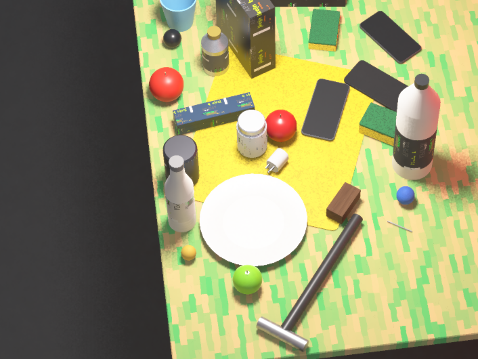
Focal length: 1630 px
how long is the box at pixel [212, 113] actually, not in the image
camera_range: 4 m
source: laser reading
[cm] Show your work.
Distance from the camera = 400.0 cm (your figure)
Edges: (175, 122), (253, 104)
Apparent size = √((253 − 175)² + (122 − 104)²) = 80 px
Actual size = distance from the camera × apparent size ÷ focal length = 400.0 × 80 ÷ 1630 = 19.6 cm
